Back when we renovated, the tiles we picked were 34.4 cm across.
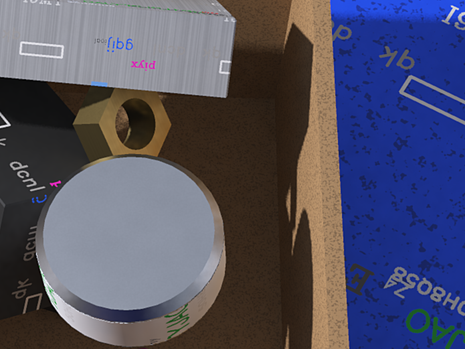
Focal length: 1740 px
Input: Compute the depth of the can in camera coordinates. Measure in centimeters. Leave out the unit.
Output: 77.5
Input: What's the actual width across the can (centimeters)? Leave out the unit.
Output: 8.3
